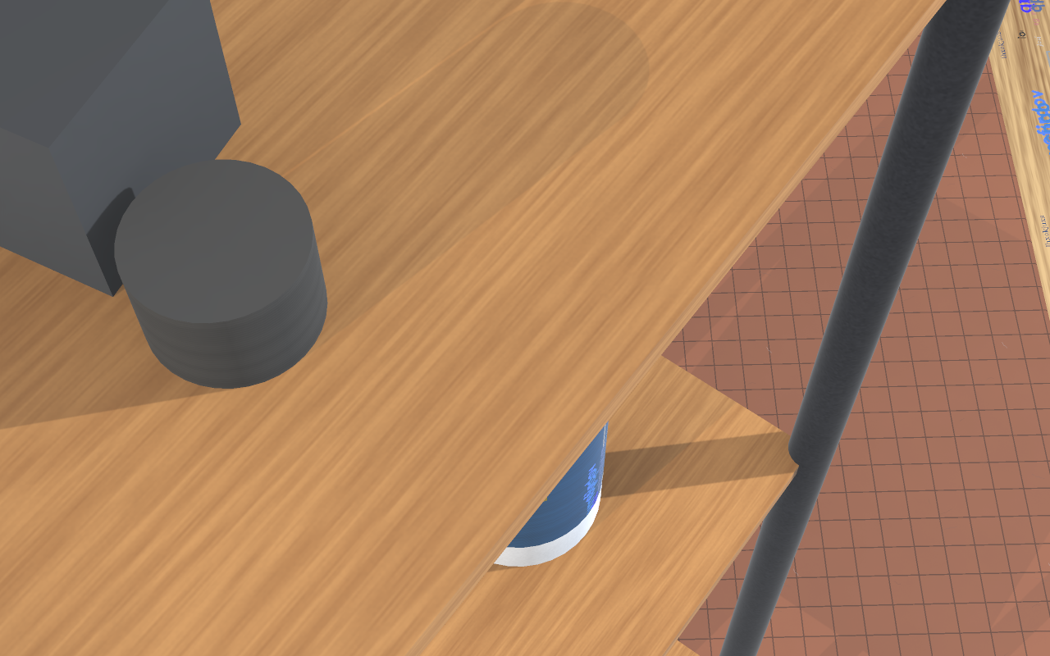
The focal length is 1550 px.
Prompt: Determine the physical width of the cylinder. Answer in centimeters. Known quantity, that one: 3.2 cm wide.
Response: 3.2 centimetres

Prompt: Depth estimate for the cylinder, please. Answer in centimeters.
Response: approx. 25.8 centimetres

